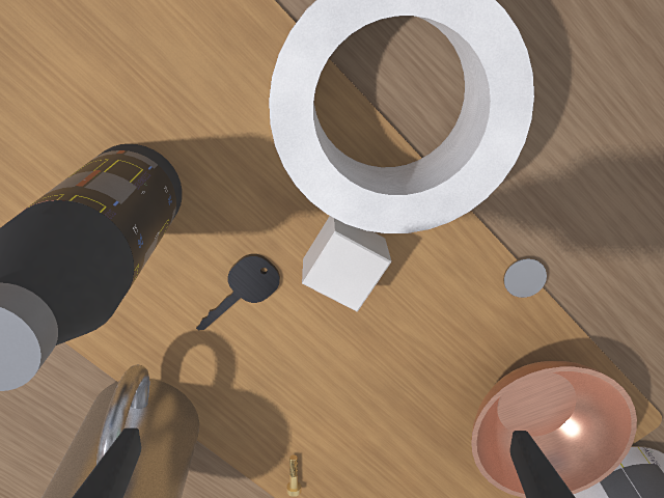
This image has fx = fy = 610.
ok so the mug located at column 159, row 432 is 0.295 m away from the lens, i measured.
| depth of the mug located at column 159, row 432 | 0.295 m |
